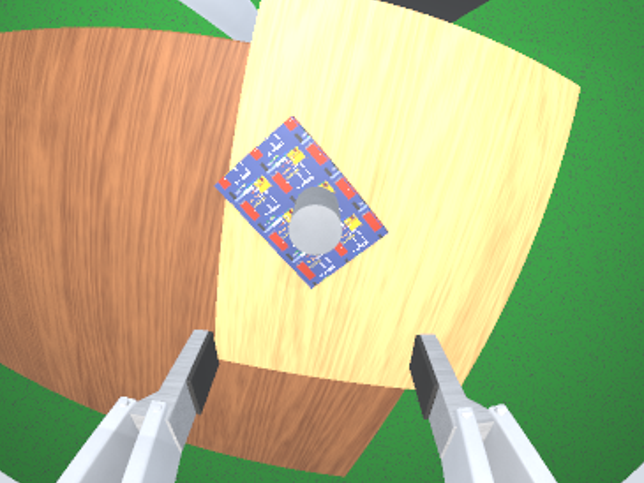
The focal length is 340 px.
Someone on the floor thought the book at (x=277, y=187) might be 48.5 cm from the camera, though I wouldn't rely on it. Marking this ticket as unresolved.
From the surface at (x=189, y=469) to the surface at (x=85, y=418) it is 75.2 cm.
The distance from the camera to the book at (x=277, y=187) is 39 cm.
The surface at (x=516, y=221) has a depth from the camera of 41.5 cm.
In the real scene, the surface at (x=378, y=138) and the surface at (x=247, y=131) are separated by 15 cm, point to point.
